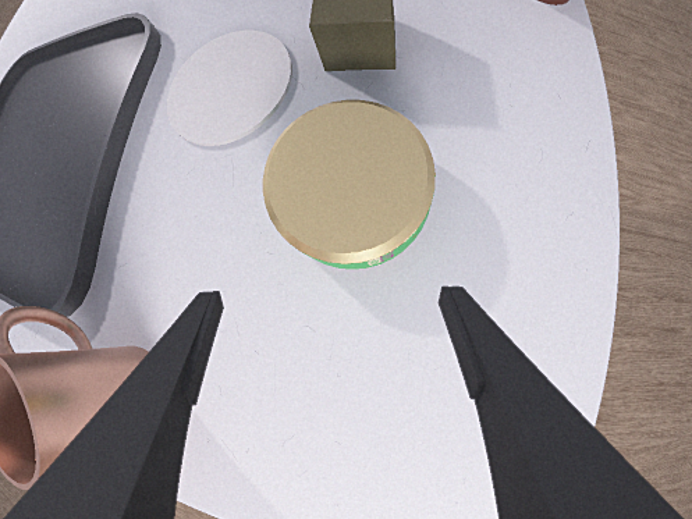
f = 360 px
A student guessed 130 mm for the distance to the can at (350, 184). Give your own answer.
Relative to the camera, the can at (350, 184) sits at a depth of 165 mm.
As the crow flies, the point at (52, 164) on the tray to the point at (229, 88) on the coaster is 189 mm.
